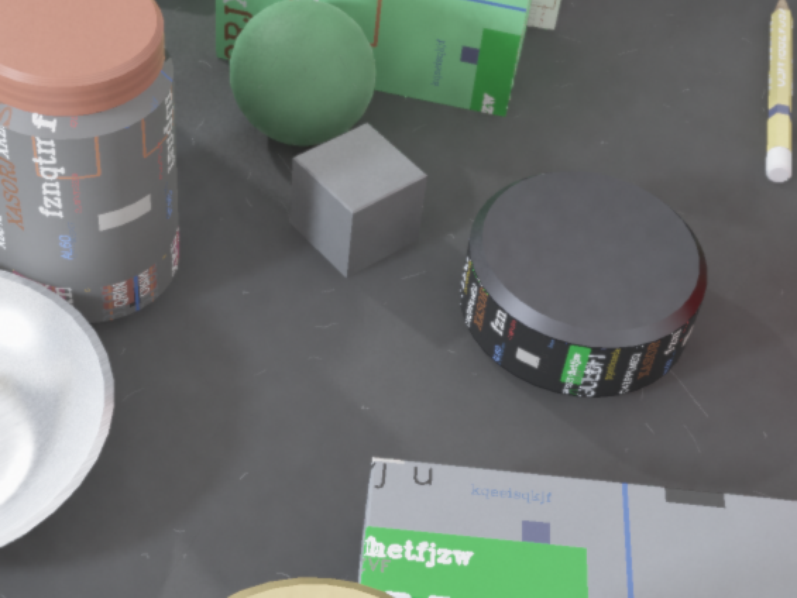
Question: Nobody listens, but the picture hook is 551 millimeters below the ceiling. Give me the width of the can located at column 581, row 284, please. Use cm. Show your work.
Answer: Depth ≈ 47.8 cm
Opposite edges: (466, 261), (698, 307)
Apparent span = √((698 - 466)² + (307 - 261)²) = 237 px
Focal length ≈ 1390 px
Actual span = depth × apparent span / focal length = 47.8 × 237 / 1390 = 8.2 cm
